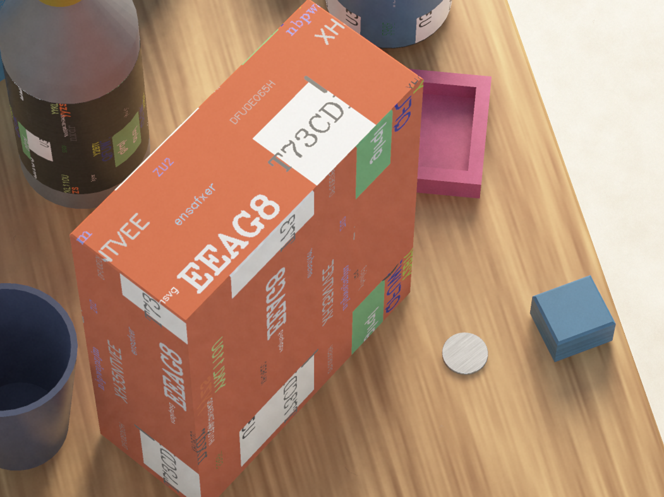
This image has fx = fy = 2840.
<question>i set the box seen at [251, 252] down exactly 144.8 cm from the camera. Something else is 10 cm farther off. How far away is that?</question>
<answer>154.8 cm.</answer>
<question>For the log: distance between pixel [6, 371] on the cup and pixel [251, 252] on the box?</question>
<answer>27.3 cm.</answer>
